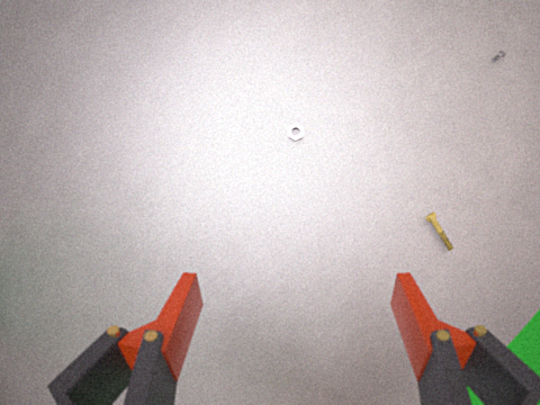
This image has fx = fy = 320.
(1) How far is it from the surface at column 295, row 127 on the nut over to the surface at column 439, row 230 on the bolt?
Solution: 15.5 cm.
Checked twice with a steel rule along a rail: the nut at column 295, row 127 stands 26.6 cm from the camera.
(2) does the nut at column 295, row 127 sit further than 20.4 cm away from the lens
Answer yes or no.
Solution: Yes.
